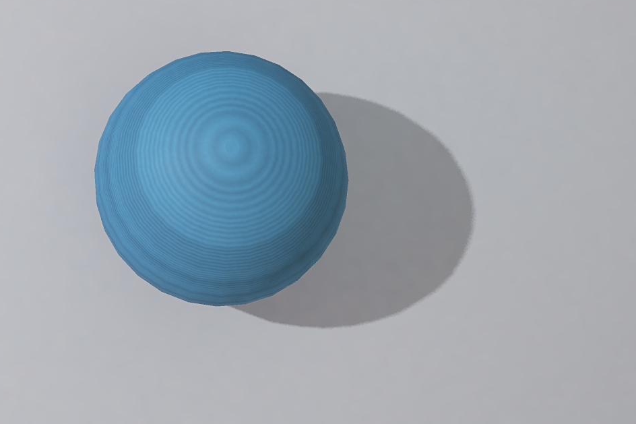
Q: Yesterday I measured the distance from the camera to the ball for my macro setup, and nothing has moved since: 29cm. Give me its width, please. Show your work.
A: Distance = 29.0 cm (given)
Opposite edges: (131, 267), (310, 88)
Span in pixels = sqrt((310 - 131)^2 + (267 - 88)^2) = 253 px
Focal length ≈ 1330 px
True span = distance * span in pixels / focal length = 29.0 * 253 / 1330 = 5.5 cm
